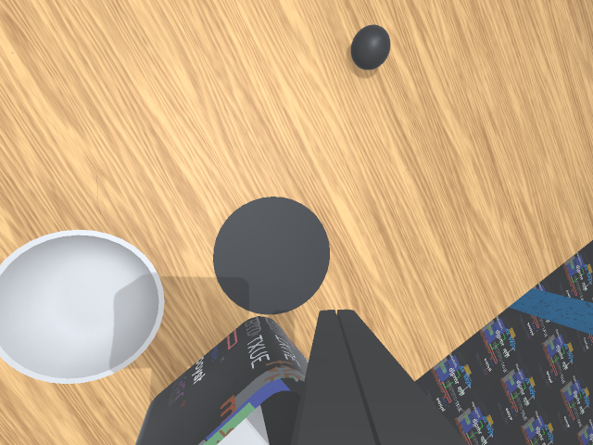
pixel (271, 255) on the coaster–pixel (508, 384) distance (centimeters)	180
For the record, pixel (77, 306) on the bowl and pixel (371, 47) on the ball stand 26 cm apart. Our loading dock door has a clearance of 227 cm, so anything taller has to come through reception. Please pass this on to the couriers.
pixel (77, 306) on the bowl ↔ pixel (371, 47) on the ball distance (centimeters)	26
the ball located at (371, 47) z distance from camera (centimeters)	20
